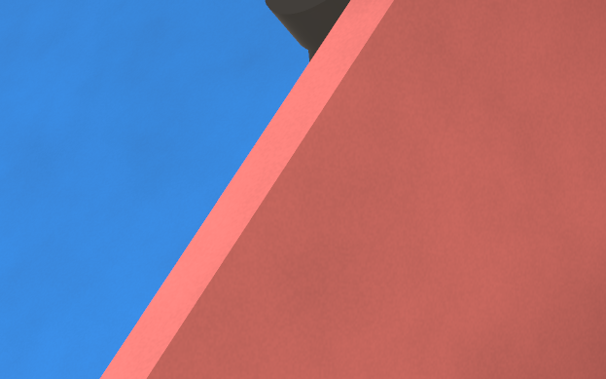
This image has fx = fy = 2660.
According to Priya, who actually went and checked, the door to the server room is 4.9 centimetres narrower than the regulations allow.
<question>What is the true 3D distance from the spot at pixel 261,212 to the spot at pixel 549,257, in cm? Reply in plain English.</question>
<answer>It comes to 8.1 cm.</answer>
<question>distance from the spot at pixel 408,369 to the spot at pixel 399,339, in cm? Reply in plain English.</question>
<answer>Just about 0.7 cm.</answer>
